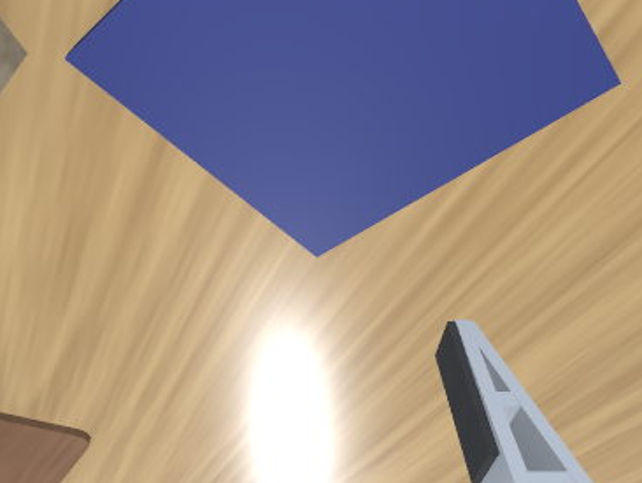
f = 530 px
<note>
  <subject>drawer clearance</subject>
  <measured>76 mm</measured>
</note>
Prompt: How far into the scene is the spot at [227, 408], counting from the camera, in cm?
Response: ~20.8 cm

